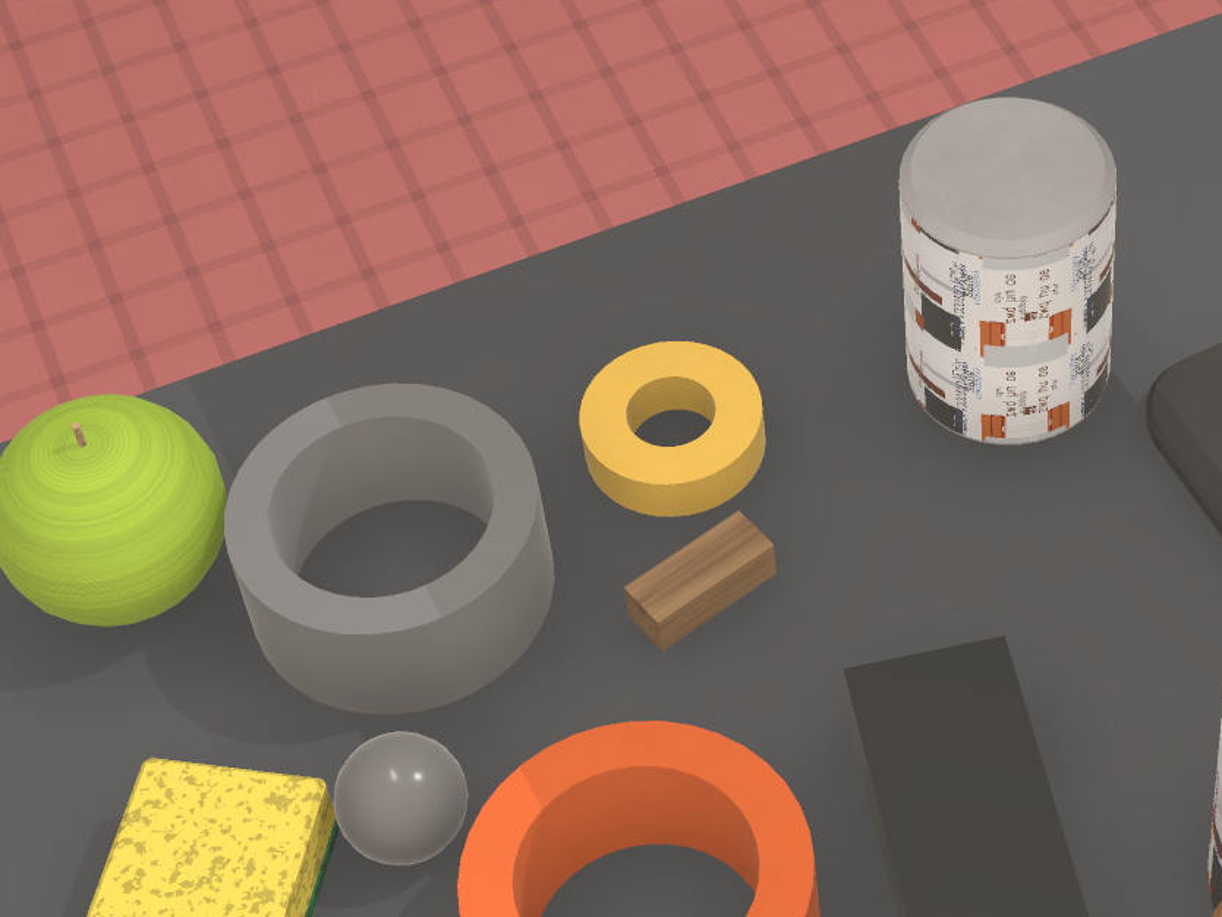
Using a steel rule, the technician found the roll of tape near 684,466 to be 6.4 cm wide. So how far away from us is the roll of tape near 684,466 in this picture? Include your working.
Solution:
Physical size = 6.4 cm (from the question)
Edges: (581, 438), (762, 418)
Apparent size = sqrt((762 - 581)^2 + (438 - 418)^2) = 182 px
Focal length ≈ 3090 px
Distance from the camera = focal length * physical size / apparent size = 3090 * 6.4 / 182 = 108.7 cm
